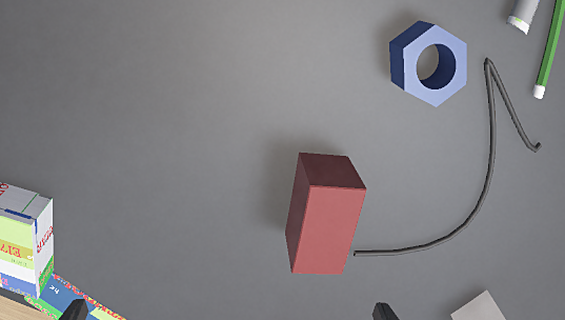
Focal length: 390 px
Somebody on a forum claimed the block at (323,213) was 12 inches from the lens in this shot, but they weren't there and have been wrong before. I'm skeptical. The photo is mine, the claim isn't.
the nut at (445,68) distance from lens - 8 inches
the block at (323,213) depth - 8 inches
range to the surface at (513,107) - 9 inches
